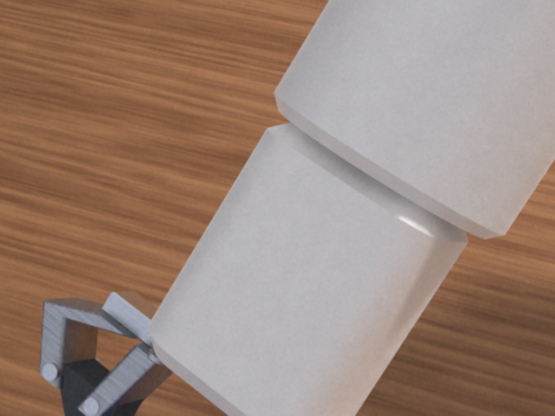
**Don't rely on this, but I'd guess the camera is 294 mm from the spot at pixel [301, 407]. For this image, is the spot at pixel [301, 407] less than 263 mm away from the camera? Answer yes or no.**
Yes

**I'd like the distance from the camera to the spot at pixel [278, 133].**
Approximately 219 mm.

